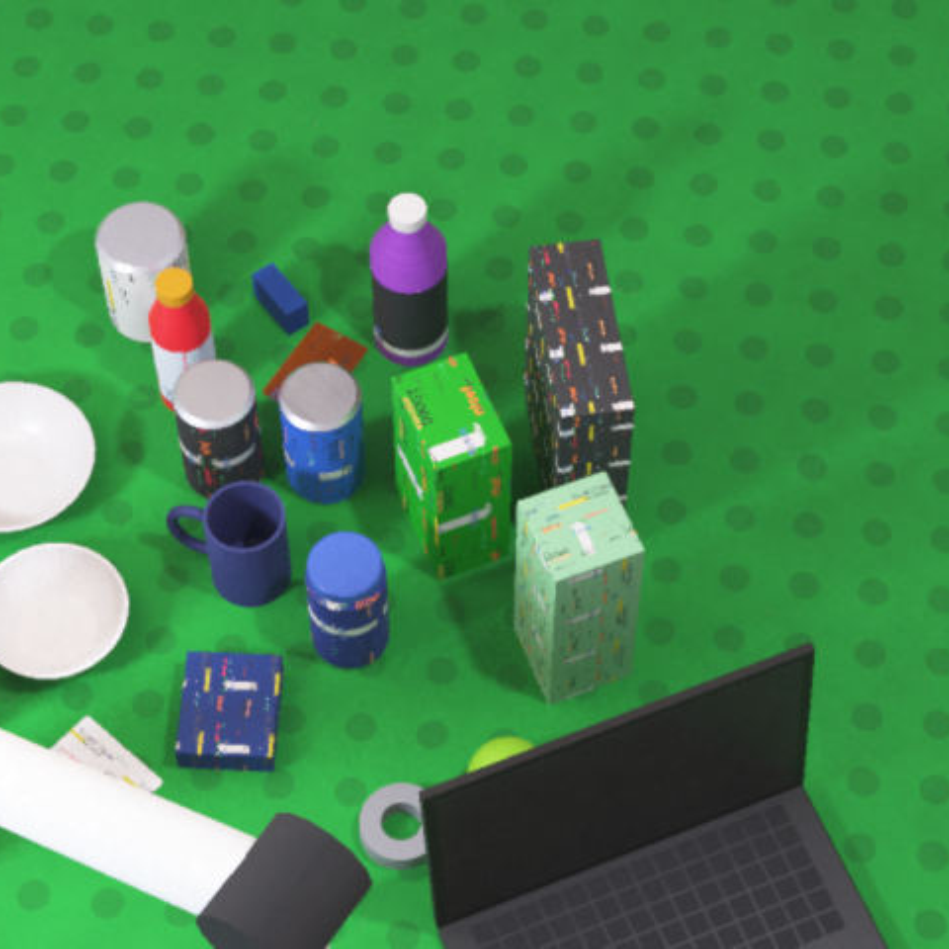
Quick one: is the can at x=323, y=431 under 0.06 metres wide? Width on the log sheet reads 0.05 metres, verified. Yes.
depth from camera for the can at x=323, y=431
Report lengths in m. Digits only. 1.74
